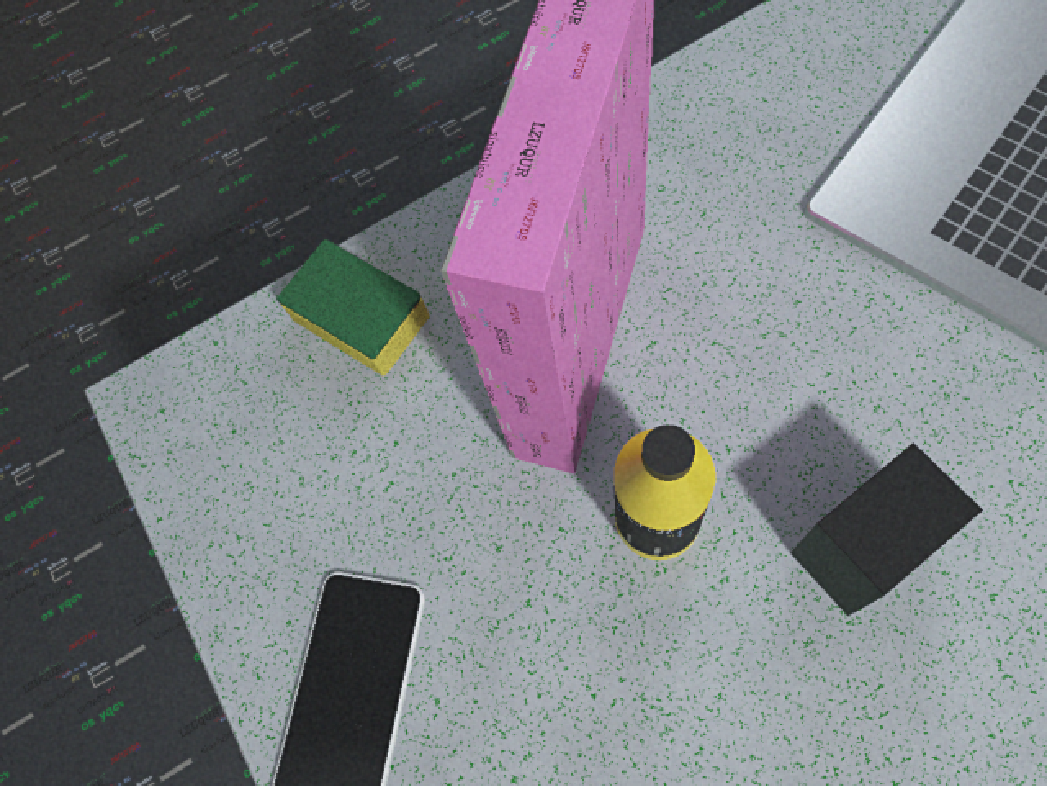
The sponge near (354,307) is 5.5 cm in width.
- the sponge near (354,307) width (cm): 5.5
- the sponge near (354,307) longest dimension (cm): 8.4
